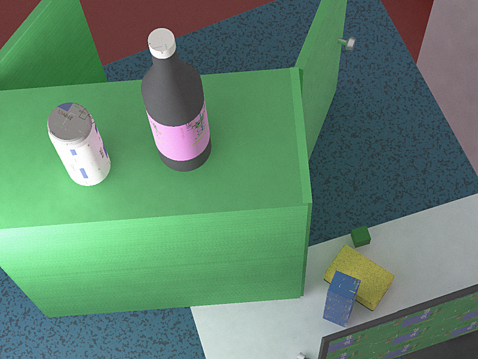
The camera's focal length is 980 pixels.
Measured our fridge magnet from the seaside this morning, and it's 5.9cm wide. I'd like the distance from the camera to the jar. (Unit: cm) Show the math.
Physical span ≈ 5.8 cm
Edge pixels: (58, 154), (99, 134)
Span in the image = √((99 − 58)² + (154 − 134)²) = 46 px
Depth = focal length × physical span / span in the image = 980 × 5.8 / 46 = 123.6 cm
